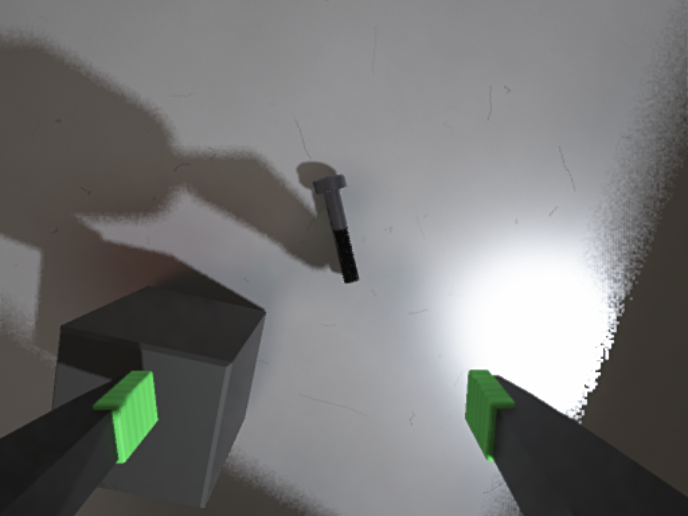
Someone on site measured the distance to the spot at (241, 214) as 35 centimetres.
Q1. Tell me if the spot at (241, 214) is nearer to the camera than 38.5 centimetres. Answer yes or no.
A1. Yes.

